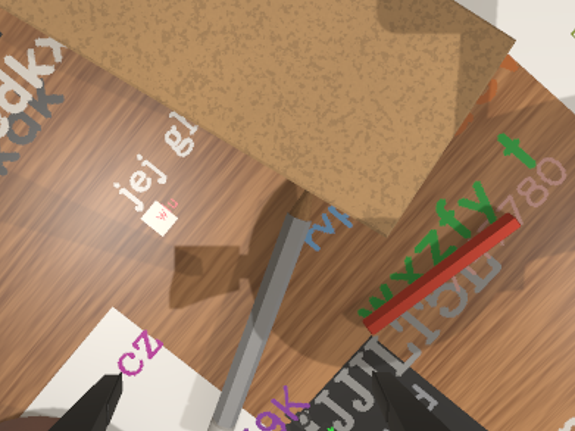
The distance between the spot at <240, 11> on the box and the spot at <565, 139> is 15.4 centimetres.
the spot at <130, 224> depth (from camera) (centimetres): 20.6
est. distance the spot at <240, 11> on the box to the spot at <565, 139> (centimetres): 15.4
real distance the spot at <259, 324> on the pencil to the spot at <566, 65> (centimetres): 15.8
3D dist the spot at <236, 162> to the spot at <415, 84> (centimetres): 9.5
